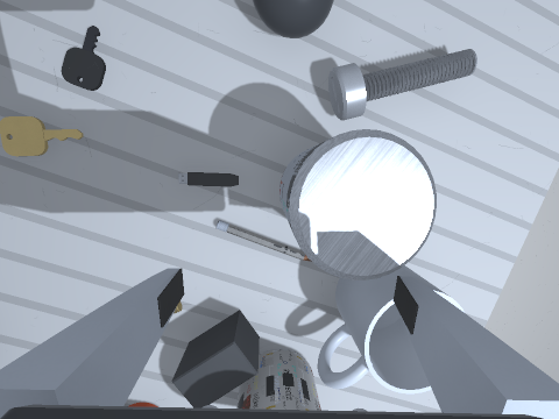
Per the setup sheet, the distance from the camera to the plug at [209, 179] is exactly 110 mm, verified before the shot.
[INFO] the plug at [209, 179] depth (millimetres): 110
